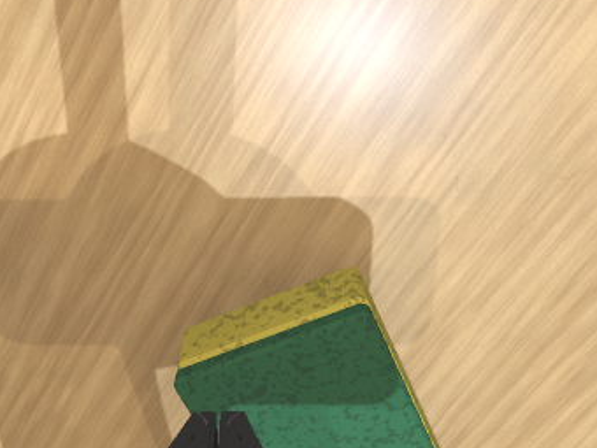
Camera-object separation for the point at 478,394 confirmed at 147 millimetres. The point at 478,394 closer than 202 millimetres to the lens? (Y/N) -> Y
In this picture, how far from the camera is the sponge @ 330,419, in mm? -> approx. 124 millimetres
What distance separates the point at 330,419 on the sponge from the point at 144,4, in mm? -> approx. 89 millimetres
